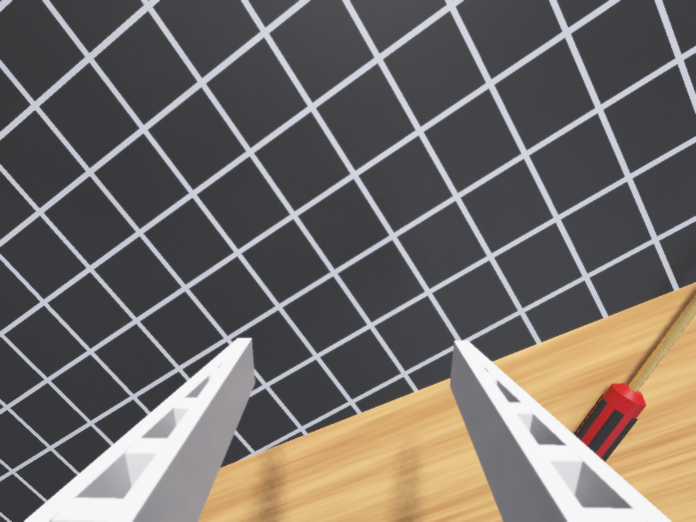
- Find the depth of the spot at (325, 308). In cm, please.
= 16
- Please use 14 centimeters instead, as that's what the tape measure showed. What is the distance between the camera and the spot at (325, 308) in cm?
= 14
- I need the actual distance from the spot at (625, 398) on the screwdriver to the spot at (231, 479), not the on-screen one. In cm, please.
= 17
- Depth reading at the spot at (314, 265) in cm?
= 14
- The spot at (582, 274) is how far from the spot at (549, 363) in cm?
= 4
